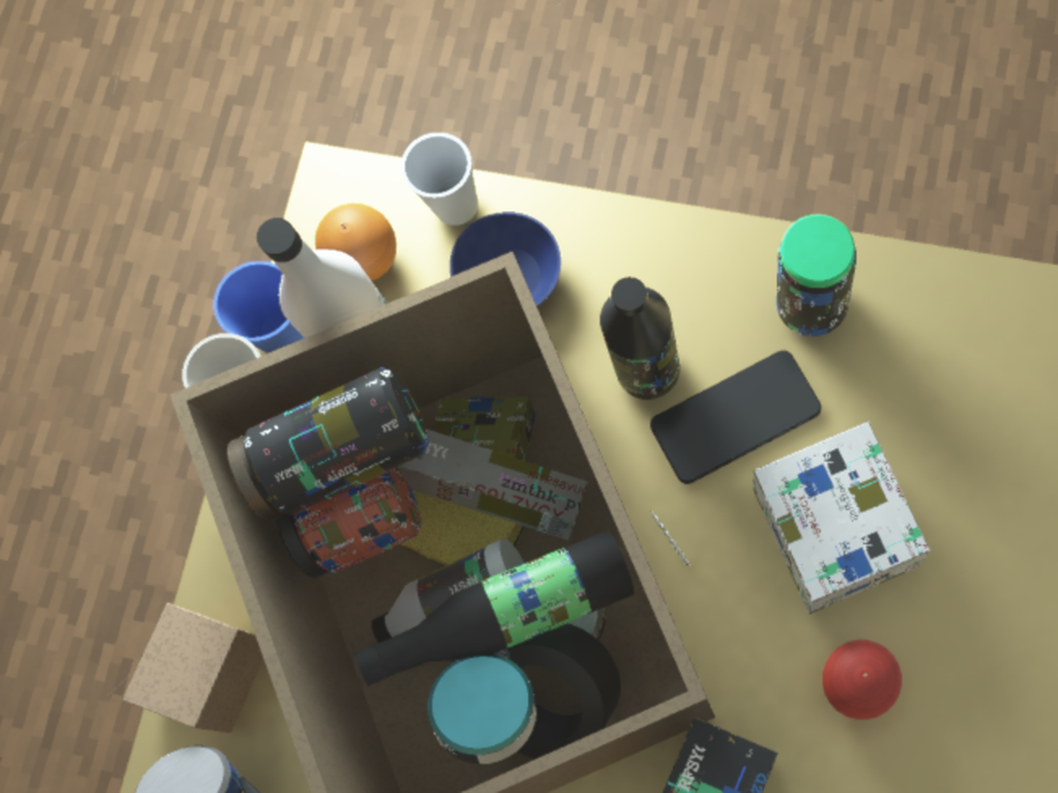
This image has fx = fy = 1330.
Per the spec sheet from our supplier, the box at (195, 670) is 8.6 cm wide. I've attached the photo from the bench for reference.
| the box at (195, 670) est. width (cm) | 8.6 |
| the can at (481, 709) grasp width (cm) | 7.4 |
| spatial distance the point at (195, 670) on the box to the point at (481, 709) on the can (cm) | 25.1 |
